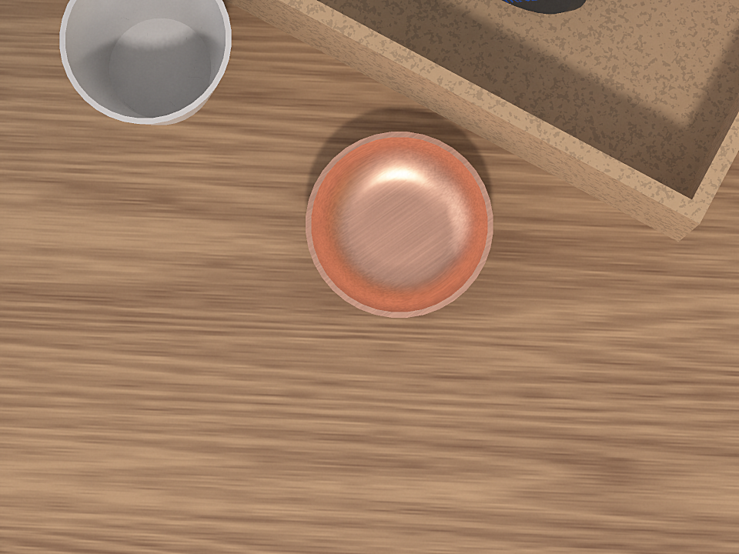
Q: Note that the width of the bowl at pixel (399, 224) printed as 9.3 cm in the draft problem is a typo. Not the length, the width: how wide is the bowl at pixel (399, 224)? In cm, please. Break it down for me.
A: Depth: about 111.4 cm
Endpoints: (305, 224), (493, 224)
Apparent size = 493 - 305 = 188 px
Focal length: about 2070 px
True size = depth * apparent size / focal length = 111.4 * 188 / 2070 = 10.1 cm
